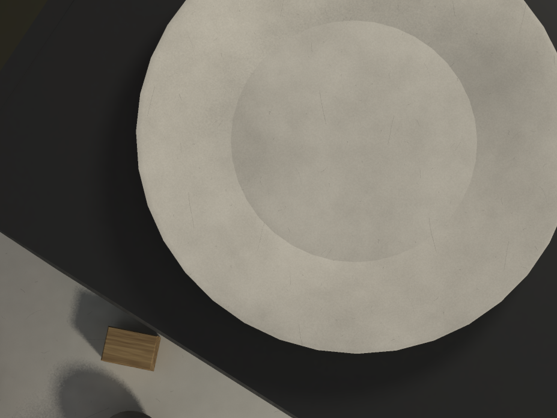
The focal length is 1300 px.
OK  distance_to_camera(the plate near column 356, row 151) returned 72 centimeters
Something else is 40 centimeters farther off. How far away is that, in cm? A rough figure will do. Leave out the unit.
112
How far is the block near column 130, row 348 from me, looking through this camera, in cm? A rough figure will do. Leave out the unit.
108
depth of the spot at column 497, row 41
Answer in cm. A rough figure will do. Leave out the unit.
72
